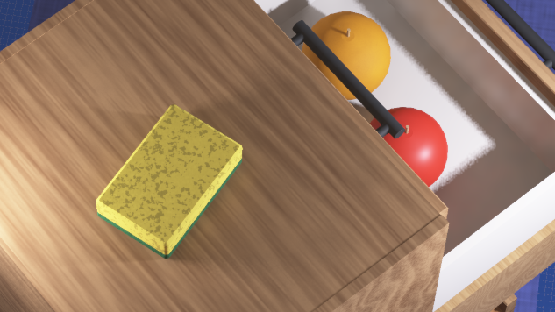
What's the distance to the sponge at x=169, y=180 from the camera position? The camera is 6.1 ft from the sponge at x=169, y=180.
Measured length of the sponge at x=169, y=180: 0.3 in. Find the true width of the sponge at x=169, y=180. 0.2 ft wide.
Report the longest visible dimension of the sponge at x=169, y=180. About 0.3 ft, going by the photo. Is 0.3 in a typo?
